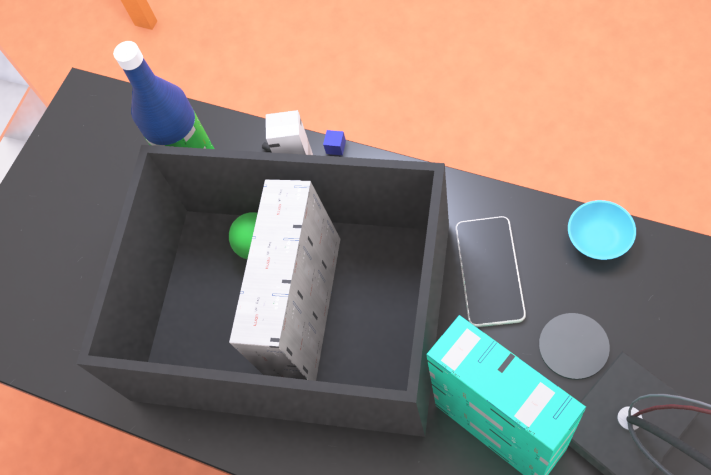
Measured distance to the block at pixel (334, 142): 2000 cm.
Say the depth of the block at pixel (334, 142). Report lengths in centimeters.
It looks closer to 122.4 cm, so I'd double-check that 2000 cm.
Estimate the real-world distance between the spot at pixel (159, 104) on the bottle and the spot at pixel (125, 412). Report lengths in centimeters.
approximately 41.3 cm
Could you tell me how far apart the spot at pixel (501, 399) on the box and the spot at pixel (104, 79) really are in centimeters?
approximately 88.3 cm
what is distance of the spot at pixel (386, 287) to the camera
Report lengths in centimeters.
approximately 113.8 cm
